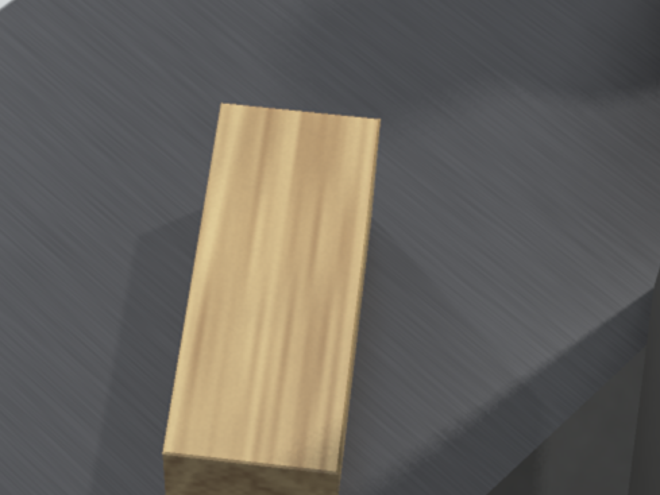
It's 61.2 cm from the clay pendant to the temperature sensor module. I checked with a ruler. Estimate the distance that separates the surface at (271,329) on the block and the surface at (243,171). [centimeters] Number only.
3.9
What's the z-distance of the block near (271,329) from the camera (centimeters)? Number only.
43.2
